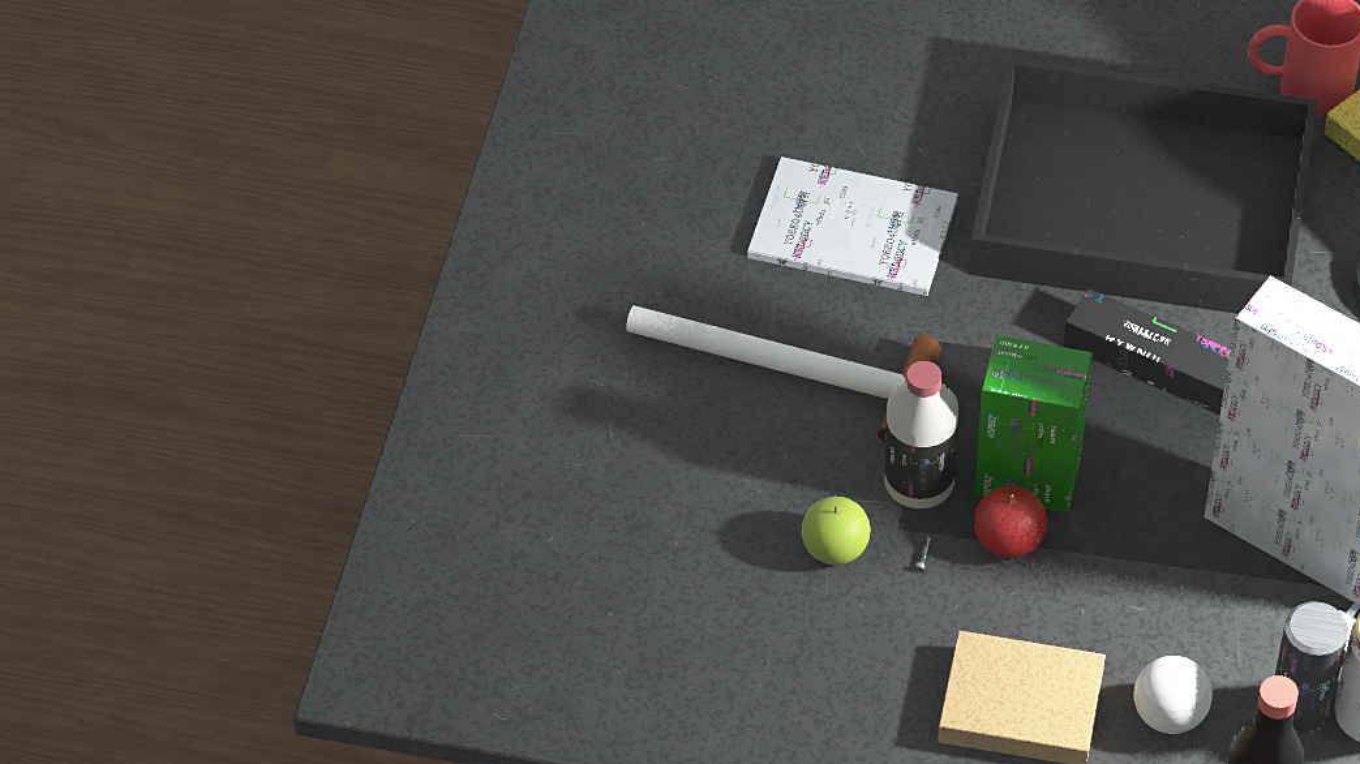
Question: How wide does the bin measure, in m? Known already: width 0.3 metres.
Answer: 0.3 metres

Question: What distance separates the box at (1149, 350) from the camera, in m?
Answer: 3.37 metres

